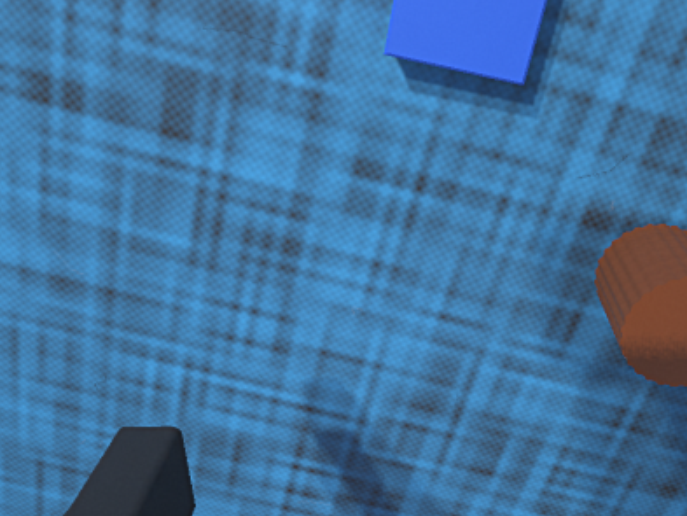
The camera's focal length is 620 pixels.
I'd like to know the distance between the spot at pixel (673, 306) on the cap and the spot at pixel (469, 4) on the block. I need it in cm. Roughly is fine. It comes to 7 centimetres.
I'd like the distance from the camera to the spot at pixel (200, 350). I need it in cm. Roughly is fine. 17 centimetres from the camera.
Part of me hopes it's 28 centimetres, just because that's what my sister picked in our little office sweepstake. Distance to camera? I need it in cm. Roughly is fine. I'd say 17 centimetres.
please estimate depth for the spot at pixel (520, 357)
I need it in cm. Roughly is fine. Around 16 centimetres.
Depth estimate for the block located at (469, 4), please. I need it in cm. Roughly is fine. Somewhere near 11 centimetres.
